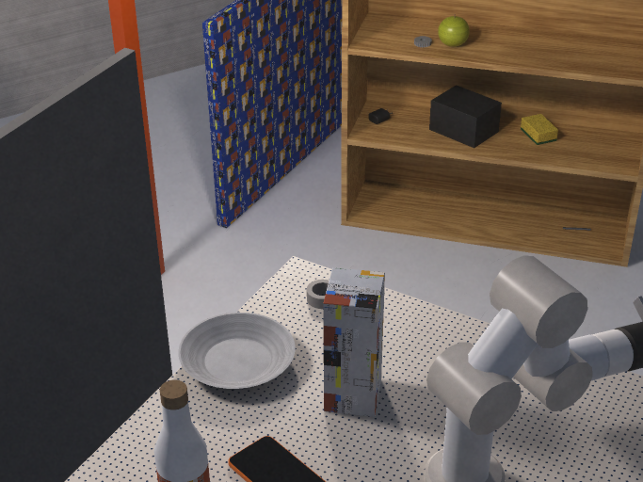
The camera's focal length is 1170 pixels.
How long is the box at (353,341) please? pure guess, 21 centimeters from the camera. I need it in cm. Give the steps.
Depth ≈ 153.1 cm
Edges: (349, 413), (354, 269)
Apparent span = √((354 − 349)² + (413 − 269)²) = 144 px
Real span = depth × apparent span / focal length = 153.1 × 144 / 1170 = 18.8 cm
